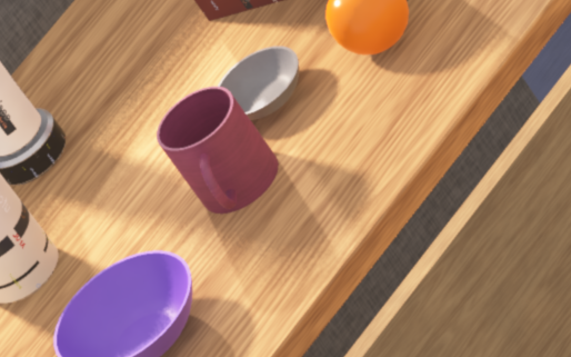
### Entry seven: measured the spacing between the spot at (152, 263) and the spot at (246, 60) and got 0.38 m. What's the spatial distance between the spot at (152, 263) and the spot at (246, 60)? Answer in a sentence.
From the spot at (152, 263) to the spot at (246, 60) it is 0.38 m.

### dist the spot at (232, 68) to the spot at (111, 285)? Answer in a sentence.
The 3D distance between the spot at (232, 68) and the spot at (111, 285) comes to 0.39 m.

